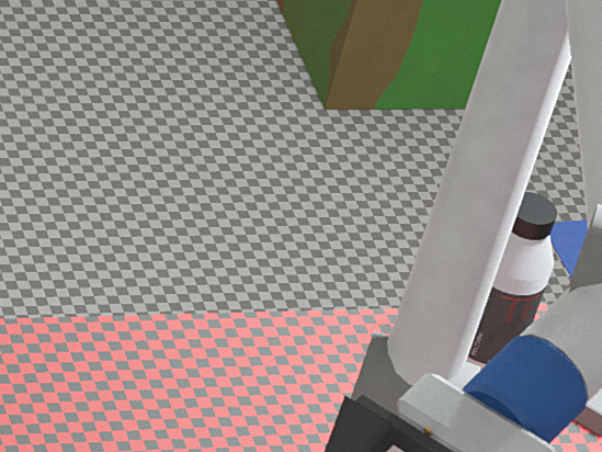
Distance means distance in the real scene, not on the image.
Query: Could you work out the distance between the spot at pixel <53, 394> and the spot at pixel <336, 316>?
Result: 0.21 m
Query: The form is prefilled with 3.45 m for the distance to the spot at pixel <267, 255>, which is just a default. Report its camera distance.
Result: 3.72 m
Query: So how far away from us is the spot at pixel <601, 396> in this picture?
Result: 2.45 m
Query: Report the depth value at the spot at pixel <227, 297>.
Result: 3.66 m
